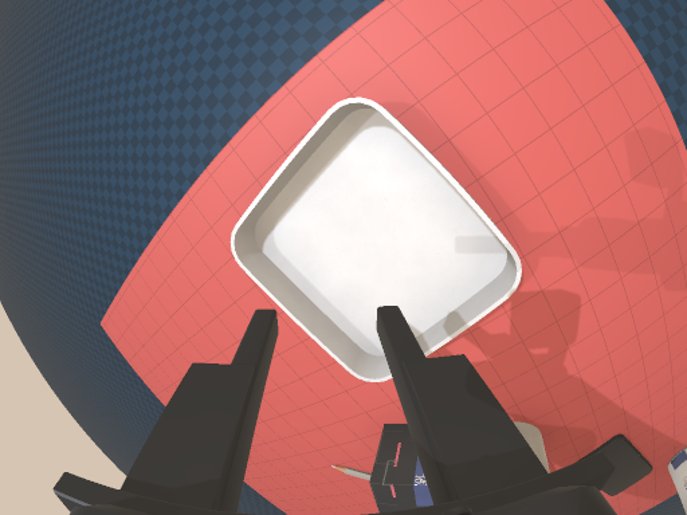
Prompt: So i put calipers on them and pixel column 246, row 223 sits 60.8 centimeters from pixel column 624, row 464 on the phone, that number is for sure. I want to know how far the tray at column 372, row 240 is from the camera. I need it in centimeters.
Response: The z-distance from the camera to the tray at column 372, row 240 is 28.3 centimeters.

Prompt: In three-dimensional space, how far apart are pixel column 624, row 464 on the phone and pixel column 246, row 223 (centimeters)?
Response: The 3D distance between pixel column 624, row 464 on the phone and pixel column 246, row 223 comes to 60.8 centimeters.

